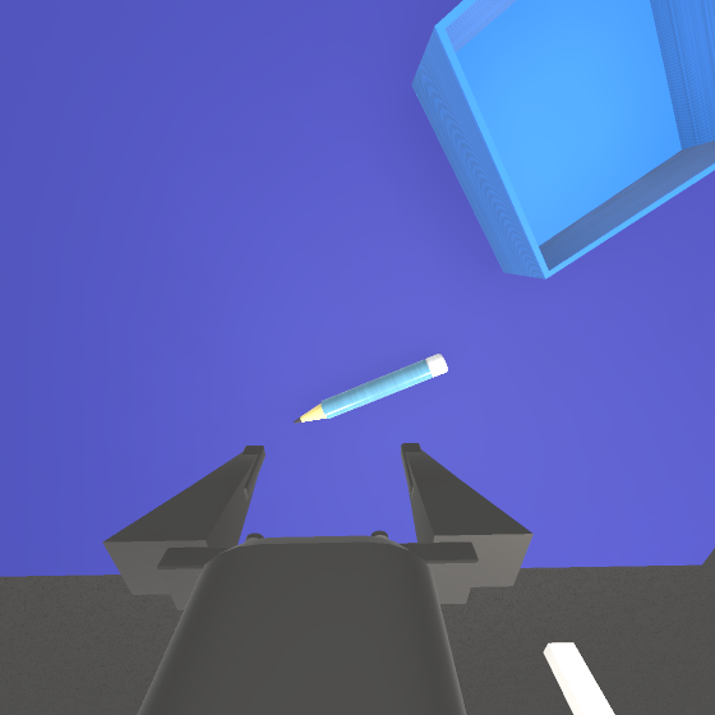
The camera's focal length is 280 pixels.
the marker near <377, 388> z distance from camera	188mm
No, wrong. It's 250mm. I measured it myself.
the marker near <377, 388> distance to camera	250mm
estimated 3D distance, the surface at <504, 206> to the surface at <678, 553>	545mm
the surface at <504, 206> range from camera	175mm
